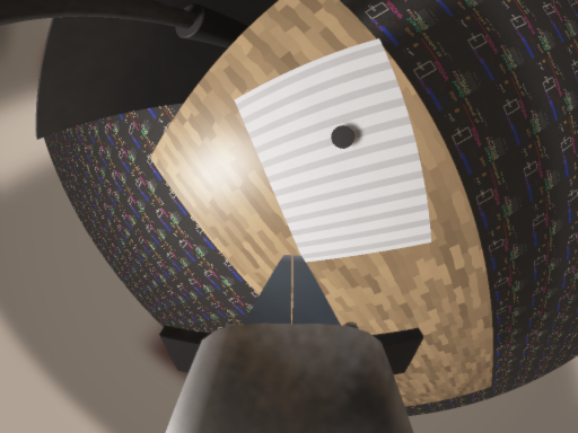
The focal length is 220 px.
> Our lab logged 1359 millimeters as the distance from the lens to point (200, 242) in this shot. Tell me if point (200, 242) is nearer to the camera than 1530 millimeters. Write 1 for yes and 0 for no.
1
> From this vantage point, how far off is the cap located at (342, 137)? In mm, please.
The distance between the lens and the cap located at (342, 137) is 288 millimeters.
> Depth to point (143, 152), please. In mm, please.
The camera depth at point (143, 152) is 1183 millimeters.
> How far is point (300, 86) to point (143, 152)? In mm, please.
The direct distance between point (300, 86) and point (143, 152) works out to 1319 millimeters.
